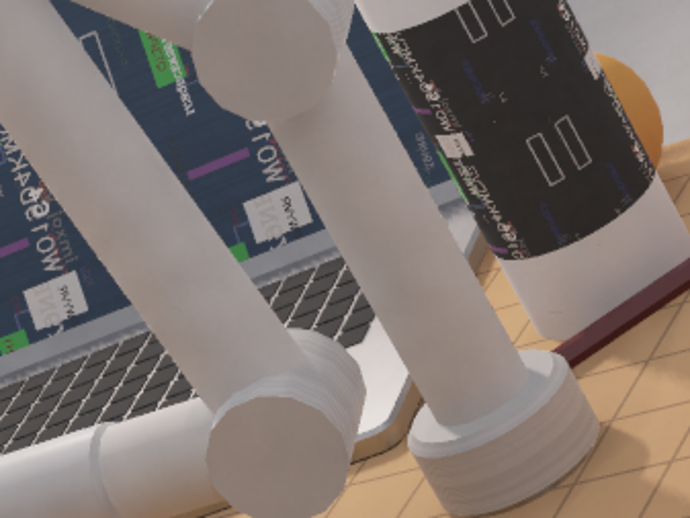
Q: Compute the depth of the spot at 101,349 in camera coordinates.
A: Approximately 1.523 metres.
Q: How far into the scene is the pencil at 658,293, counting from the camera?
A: Approximately 1.242 metres.
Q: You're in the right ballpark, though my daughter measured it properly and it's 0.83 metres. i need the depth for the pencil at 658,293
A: 0.83 metres.
